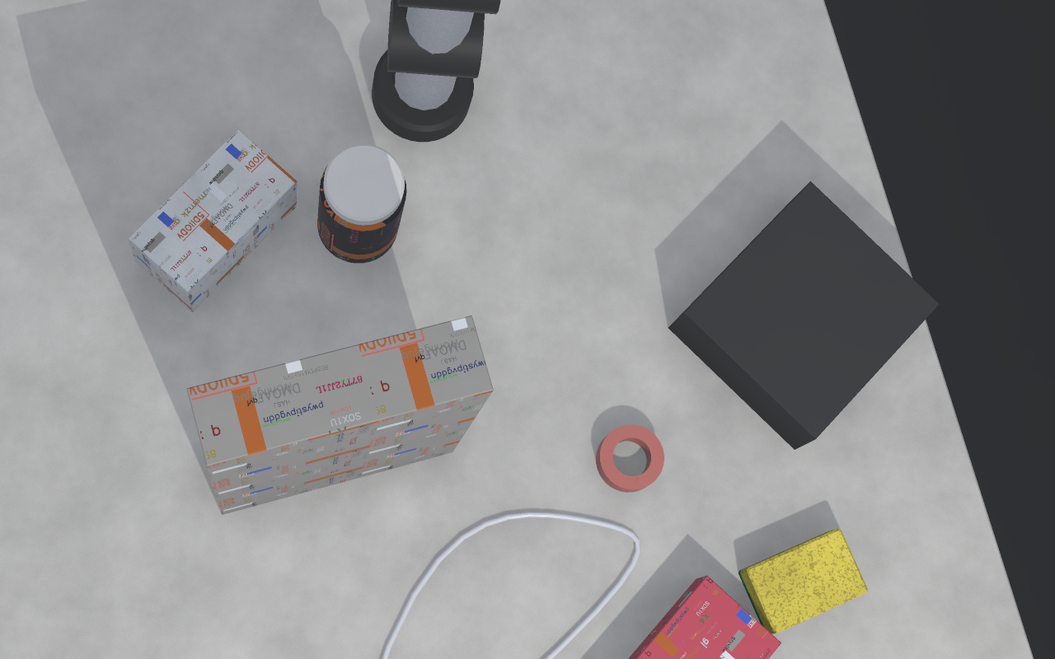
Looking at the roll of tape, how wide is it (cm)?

about 5.6 centimetres

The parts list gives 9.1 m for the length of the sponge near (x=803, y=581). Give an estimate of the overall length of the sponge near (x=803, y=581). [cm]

I think there's been a mix-up: it looks like 9.1 centimetres, not 9.1 m.

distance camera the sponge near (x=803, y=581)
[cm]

about 141.6 centimetres

